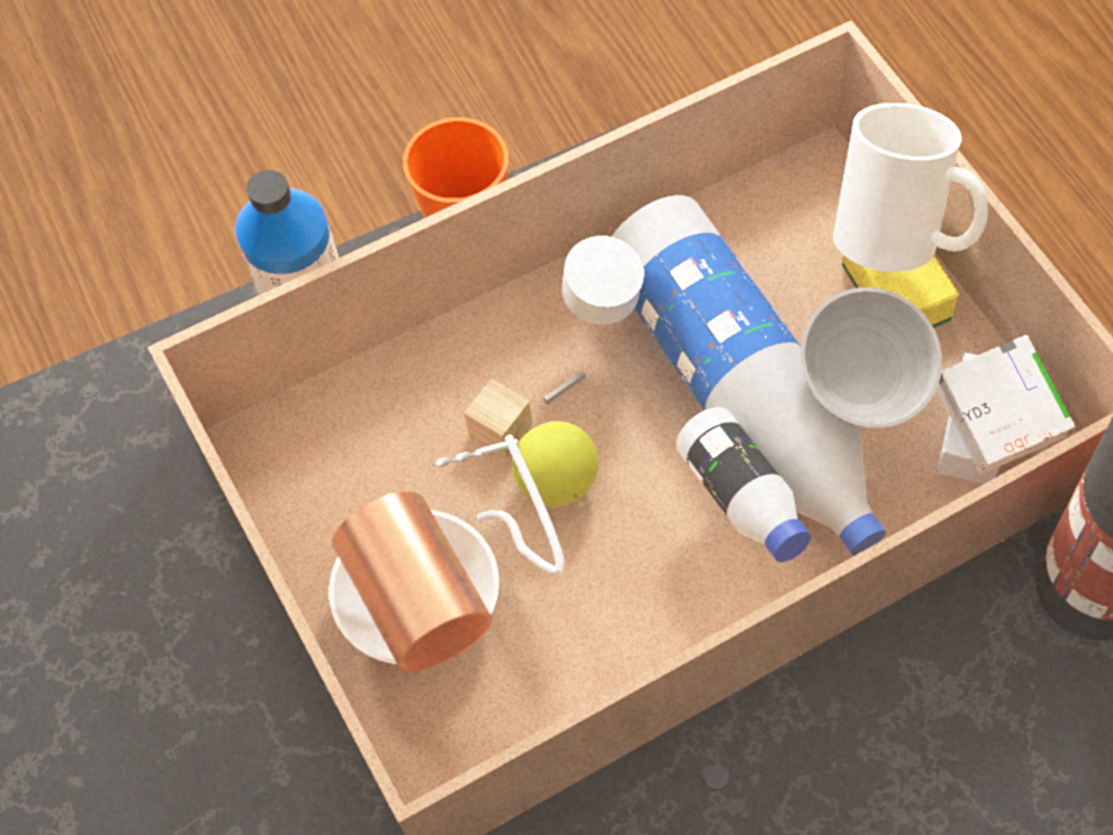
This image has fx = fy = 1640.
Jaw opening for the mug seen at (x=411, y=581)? About 2.7 inches.
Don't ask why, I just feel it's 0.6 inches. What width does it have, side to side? About 2.7 inches.
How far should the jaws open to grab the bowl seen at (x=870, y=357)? About 4 inches.
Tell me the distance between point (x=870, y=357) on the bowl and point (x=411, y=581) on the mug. About 14.9 inches.
